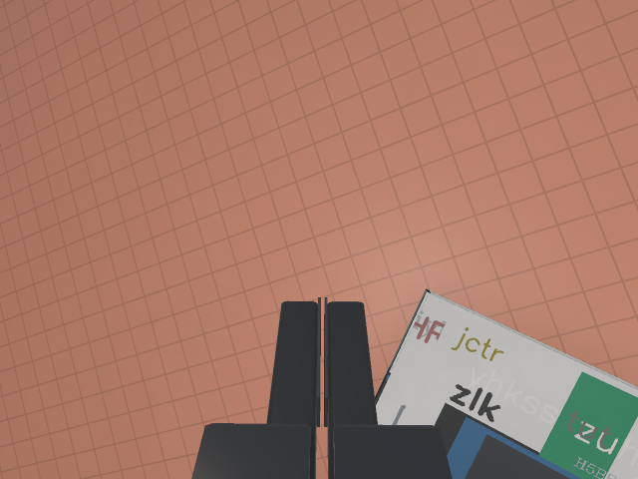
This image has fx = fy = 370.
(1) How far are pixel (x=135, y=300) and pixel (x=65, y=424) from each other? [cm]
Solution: Straight line: 10.3 cm.
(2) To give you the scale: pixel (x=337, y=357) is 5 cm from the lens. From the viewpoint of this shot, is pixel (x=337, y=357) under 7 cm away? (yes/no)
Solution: Yes
